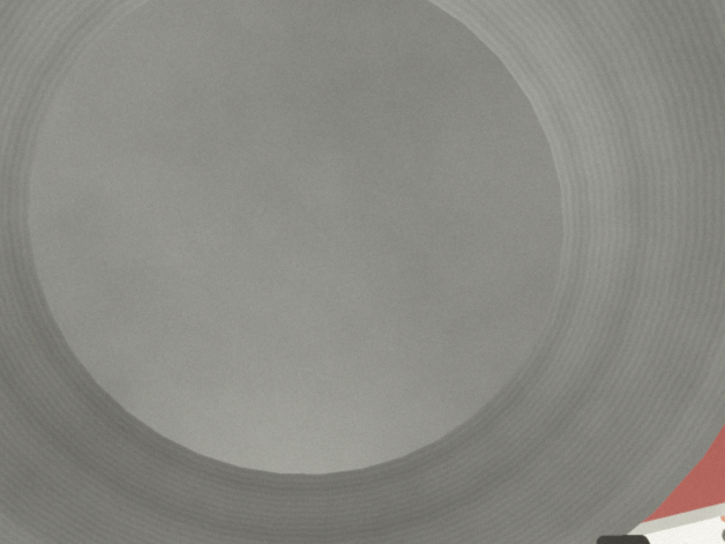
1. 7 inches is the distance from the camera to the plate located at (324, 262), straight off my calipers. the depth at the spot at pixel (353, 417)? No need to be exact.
About 8 inches.
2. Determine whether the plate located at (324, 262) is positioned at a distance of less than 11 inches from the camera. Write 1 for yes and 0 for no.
1
